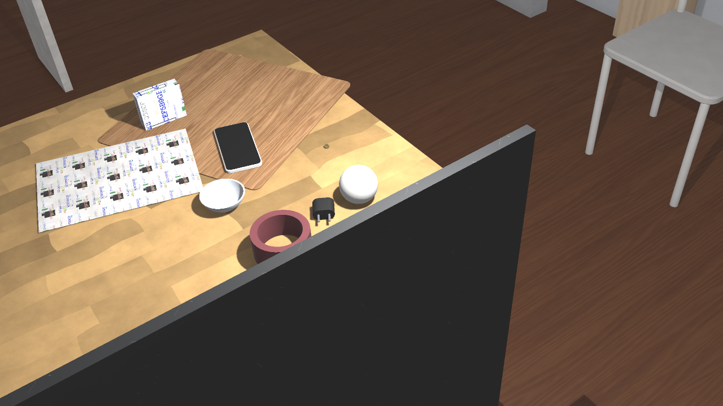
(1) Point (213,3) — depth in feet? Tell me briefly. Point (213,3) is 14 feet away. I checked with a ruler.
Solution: Along the camera's viewing axis, point (213,3) is 14 feet out.
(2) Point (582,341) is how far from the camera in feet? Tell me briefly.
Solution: The camera sees point (582,341) at a depth of 7.9 feet.
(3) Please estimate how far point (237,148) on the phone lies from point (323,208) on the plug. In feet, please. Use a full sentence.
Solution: In the real scene, point (237,148) on the phone and point (323,208) on the plug are separated by 1 foot, point to point.
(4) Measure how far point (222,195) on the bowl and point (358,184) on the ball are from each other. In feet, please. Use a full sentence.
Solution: The distance from point (222,195) on the bowl to point (358,184) on the ball is 0.9 feet.
